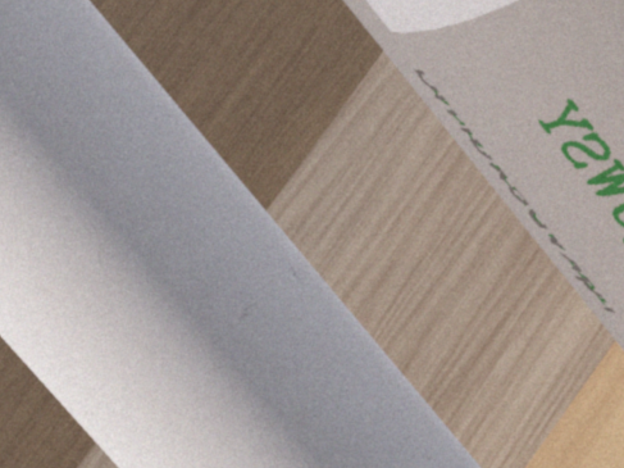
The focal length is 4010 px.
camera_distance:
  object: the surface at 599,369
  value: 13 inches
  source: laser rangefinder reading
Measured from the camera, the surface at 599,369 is 13 inches away.
